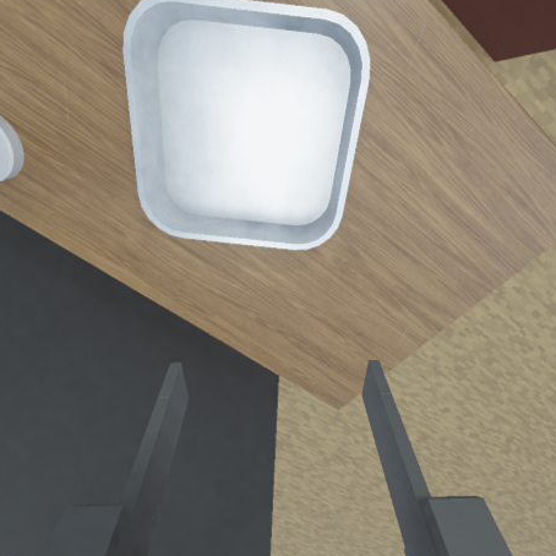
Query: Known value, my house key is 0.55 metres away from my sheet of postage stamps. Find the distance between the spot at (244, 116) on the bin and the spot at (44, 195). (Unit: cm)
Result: A straight line from the spot at (244, 116) on the bin to the spot at (44, 195) would be 29.5 centimeters long.
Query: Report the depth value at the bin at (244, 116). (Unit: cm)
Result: The distance between the lens and the bin at (244, 116) is 37 centimeters.
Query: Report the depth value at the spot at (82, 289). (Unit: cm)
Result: The spot at (82, 289) sits 70.6 centimeters from the camera.
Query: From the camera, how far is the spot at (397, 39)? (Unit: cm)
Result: The distance between the lens and the spot at (397, 39) is 33.1 centimeters.
